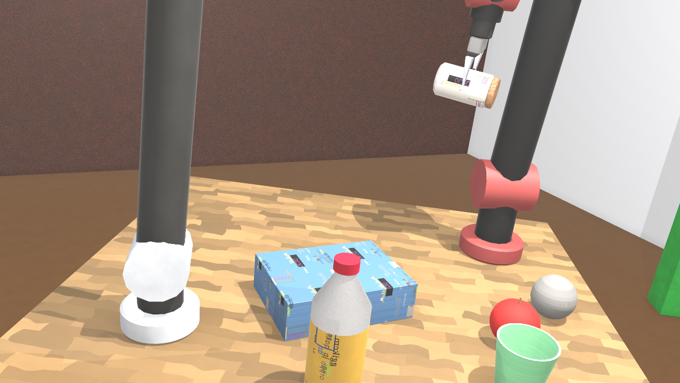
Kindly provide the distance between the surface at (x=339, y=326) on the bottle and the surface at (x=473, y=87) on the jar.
roughly 879 mm
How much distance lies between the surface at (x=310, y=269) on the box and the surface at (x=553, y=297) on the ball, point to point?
roughly 386 mm
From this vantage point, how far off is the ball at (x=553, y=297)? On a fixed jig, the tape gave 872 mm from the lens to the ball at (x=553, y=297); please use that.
872 mm
